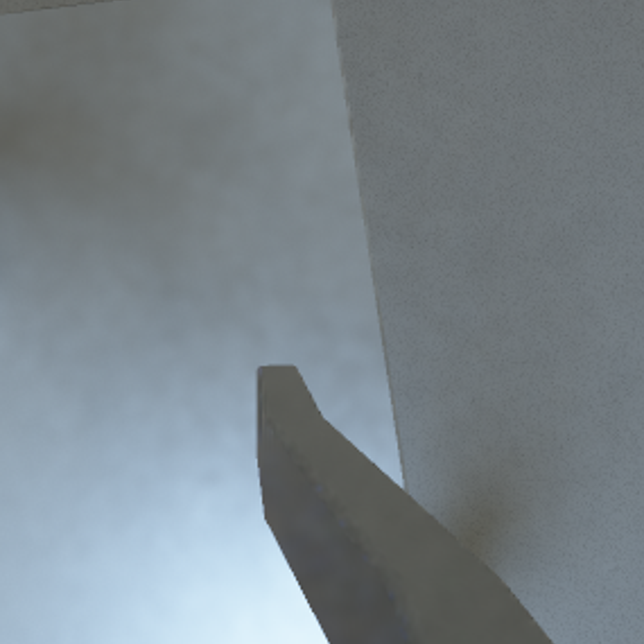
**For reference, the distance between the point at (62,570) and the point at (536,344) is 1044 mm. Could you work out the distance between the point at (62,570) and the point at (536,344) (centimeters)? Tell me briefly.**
I get 104.4 centimeters.

